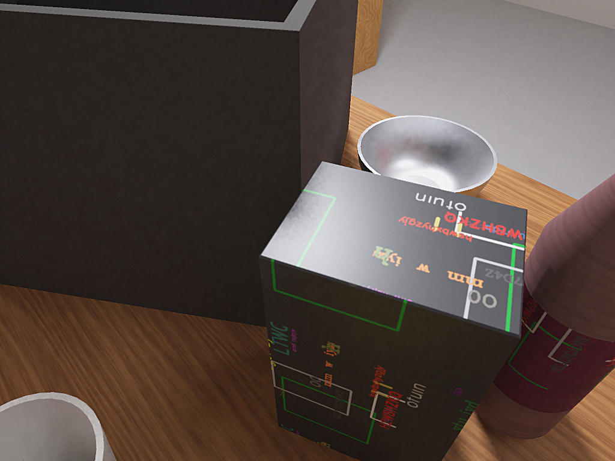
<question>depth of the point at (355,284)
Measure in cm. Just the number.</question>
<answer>15.1</answer>
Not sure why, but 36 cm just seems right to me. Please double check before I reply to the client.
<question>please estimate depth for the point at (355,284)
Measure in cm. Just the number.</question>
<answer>15.1</answer>
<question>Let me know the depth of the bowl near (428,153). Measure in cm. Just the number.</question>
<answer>46.3</answer>
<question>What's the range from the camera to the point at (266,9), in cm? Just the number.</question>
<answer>44.7</answer>
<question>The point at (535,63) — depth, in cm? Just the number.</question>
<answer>223.5</answer>
